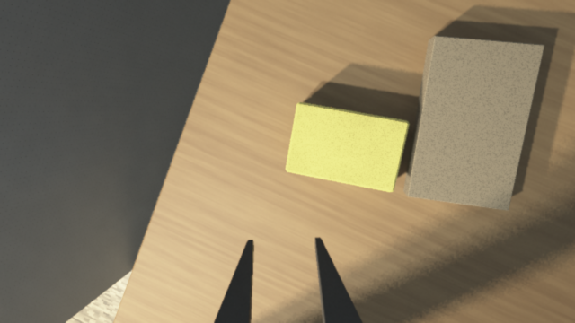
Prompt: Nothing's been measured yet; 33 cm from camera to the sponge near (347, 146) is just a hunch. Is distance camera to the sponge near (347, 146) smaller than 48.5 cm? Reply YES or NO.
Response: YES

